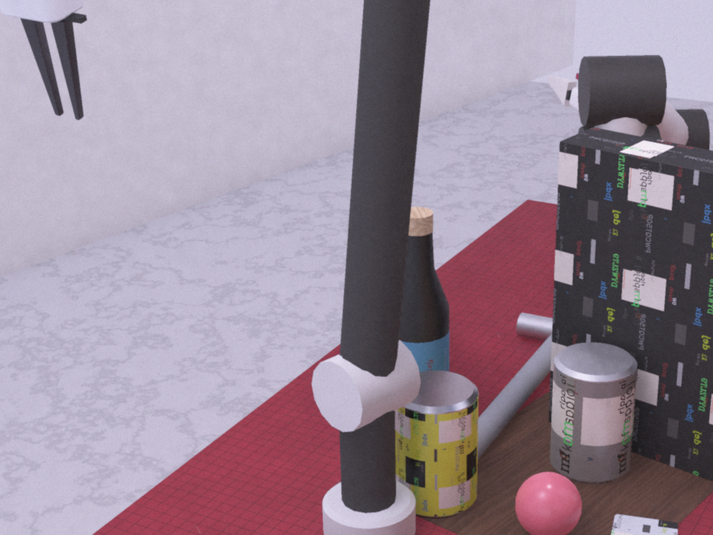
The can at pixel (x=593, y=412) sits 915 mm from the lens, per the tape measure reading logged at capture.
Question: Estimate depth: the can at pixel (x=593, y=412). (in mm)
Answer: 915 mm

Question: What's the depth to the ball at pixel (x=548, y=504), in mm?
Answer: about 853 mm

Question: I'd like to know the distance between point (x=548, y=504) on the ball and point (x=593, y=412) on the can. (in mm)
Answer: about 93 mm

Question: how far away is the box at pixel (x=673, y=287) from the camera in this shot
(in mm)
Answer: about 910 mm

